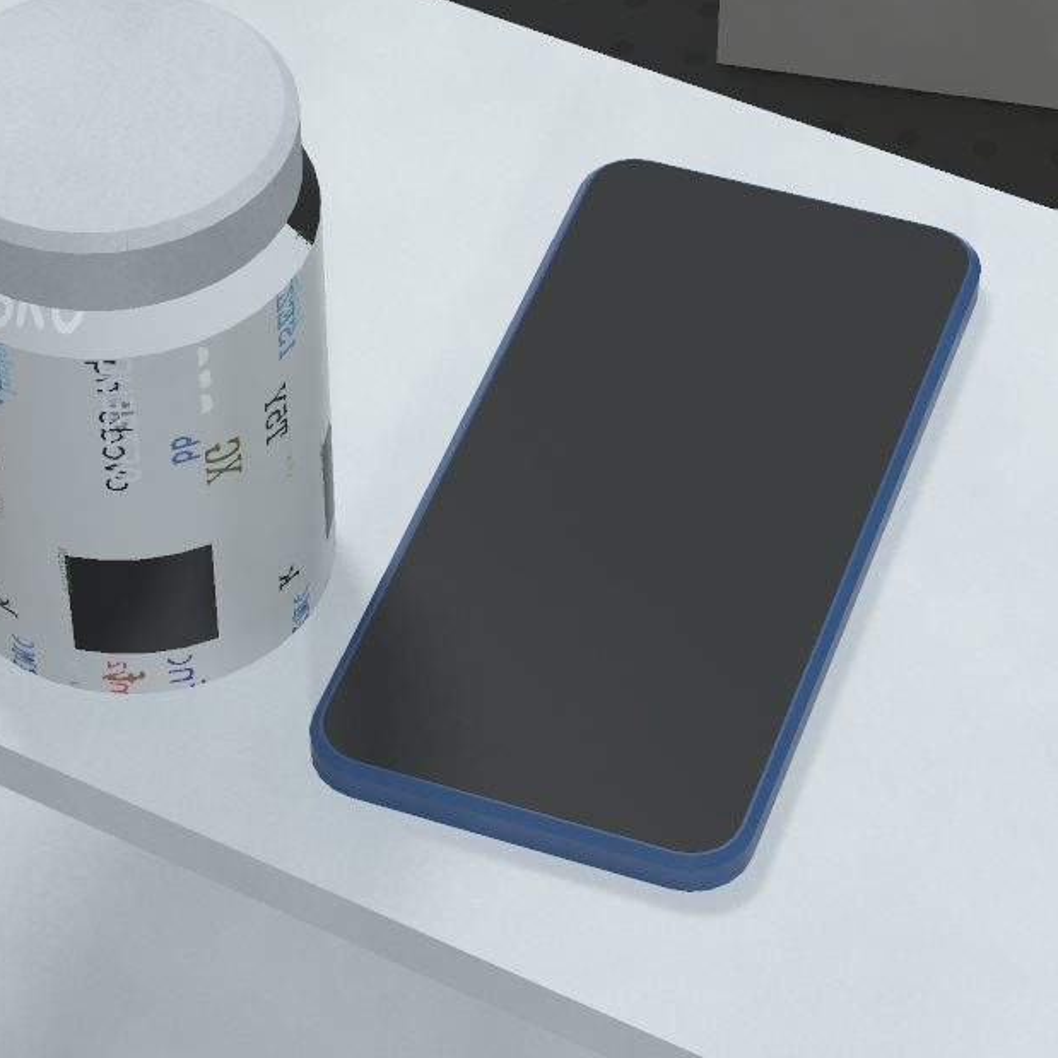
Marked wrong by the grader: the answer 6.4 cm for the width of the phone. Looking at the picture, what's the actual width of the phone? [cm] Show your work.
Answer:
Distance from the camera ≈ 66.0 cm
Endpoints: (455, 435), (856, 597)
Apparent size = √((856 − 455)² + (597 − 435)²) = 432 px
Focal length ≈ 4260 px
Real size = distance from the camera × apparent size / focal length = 66.0 × 432 / 4260 = 6.7 cm
